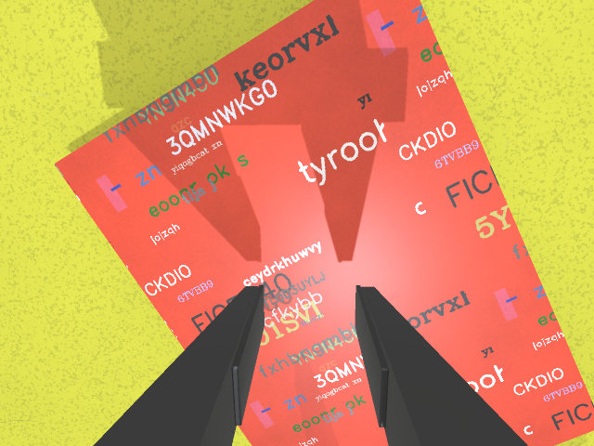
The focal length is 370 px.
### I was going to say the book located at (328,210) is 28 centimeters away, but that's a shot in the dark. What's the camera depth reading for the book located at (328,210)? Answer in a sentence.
Relative to the camera, the book located at (328,210) sits at a depth of 13 centimeters.

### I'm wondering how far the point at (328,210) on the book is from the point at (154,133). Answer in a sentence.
The direct distance between the point at (328,210) on the book and the point at (154,133) works out to 7 centimeters.

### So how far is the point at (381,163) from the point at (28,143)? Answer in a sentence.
Taking depth into account, the point at (381,163) and the point at (28,143) are 13 centimeters apart.

